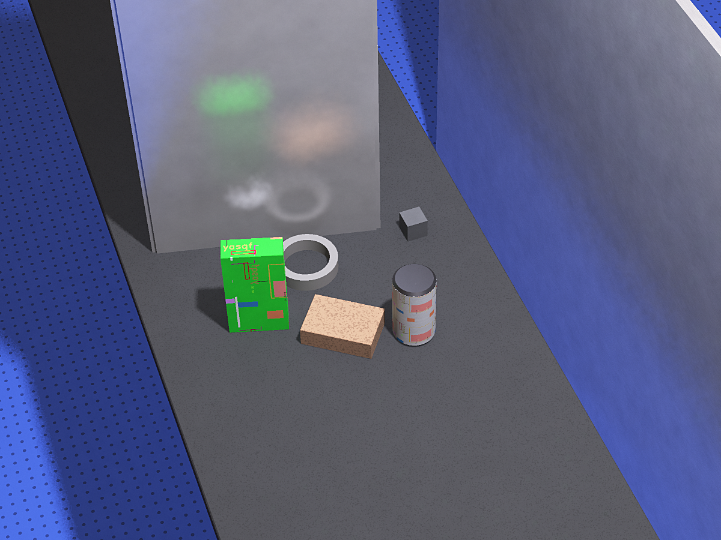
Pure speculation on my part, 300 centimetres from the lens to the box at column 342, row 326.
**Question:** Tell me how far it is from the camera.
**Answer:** 244 centimetres

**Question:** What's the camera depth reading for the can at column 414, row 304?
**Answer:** 238 centimetres

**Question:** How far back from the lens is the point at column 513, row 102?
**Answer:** 319 centimetres

